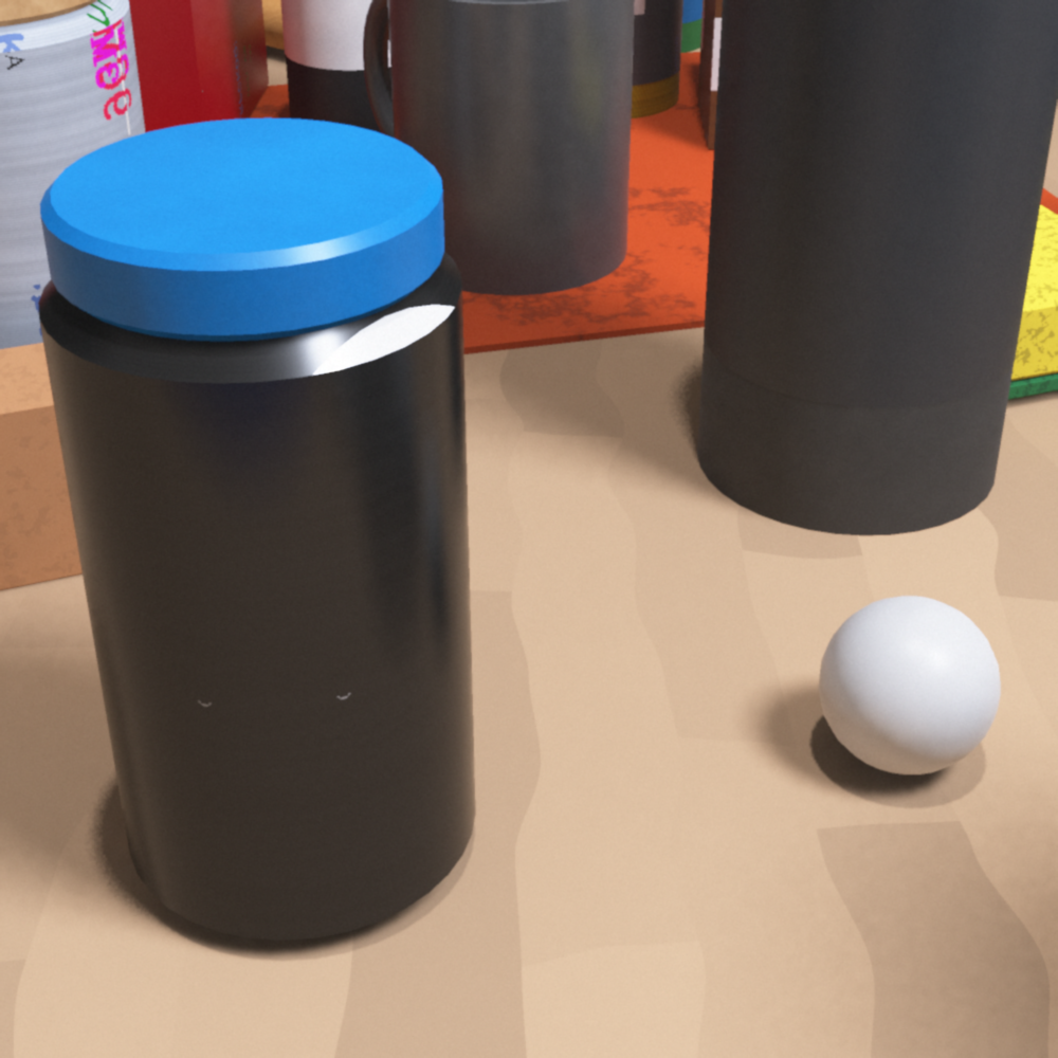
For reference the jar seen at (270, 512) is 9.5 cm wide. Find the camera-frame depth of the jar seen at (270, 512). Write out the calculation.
Real span = 9.5 cm (as stated)
Edges: (80, 559), (466, 495)
Span in pixels = √((466 - 80)² + (559 - 495)²) = 391 px
Focal length ≈ 1710 px
Distance from the camera = focal length × real span / span in pixels = 1710 × 9.5 / 391 = 41.5 cm
